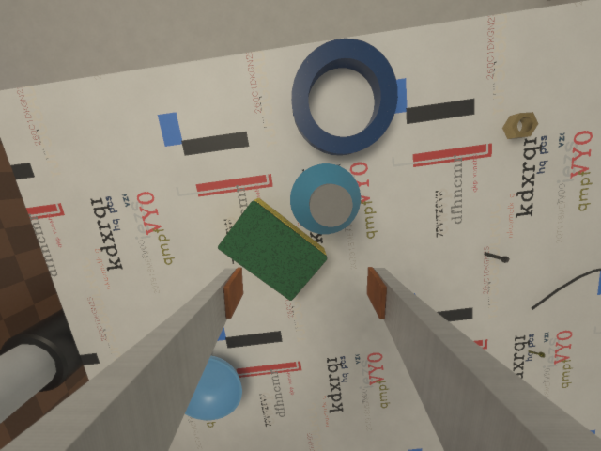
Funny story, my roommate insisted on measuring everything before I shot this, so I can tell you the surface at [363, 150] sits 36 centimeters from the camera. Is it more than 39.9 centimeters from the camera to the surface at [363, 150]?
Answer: no
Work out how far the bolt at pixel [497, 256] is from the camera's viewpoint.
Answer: approximately 38.6 centimeters
